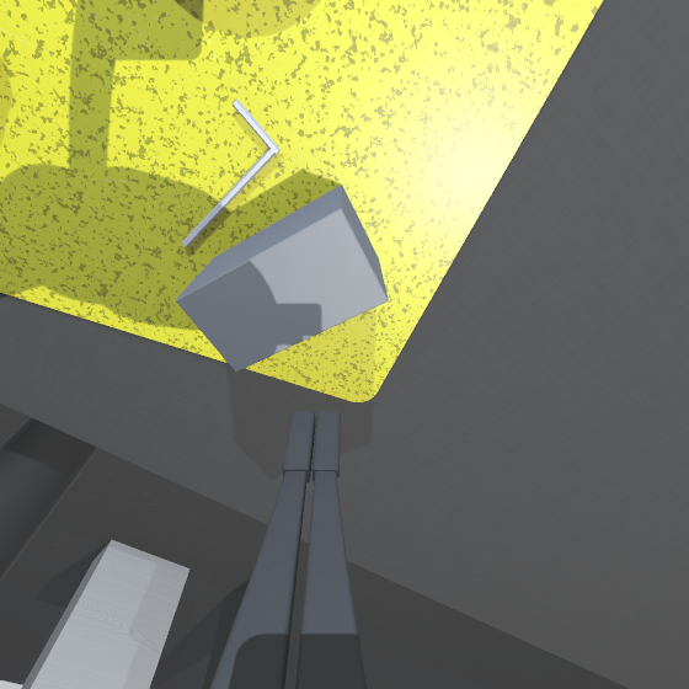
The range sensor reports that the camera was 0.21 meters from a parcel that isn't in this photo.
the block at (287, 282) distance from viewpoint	0.154 meters.
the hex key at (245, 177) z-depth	0.182 meters.
